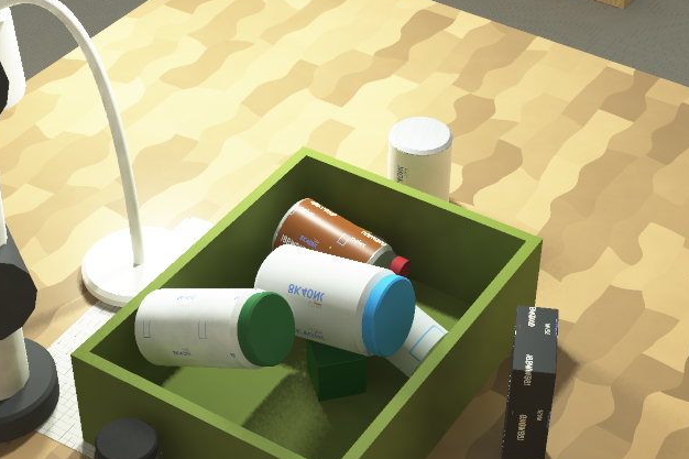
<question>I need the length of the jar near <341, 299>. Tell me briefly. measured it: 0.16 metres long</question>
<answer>It's 0.16 metres long.</answer>
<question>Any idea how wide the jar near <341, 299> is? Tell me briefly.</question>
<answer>0.08 metres</answer>
